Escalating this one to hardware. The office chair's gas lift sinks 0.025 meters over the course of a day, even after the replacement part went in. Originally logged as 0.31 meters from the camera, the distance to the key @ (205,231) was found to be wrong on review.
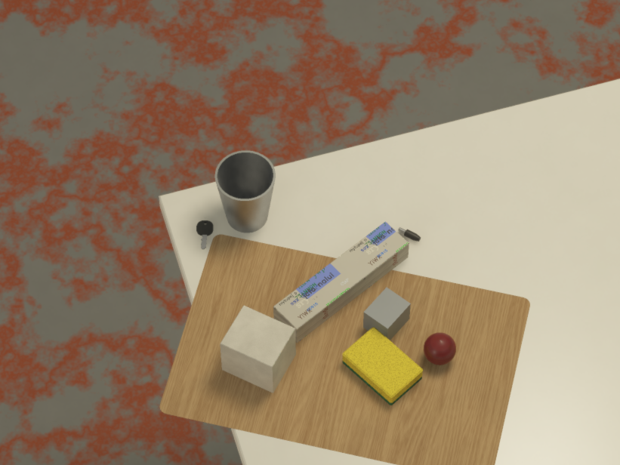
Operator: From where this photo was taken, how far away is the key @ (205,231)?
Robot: 2.92 meters
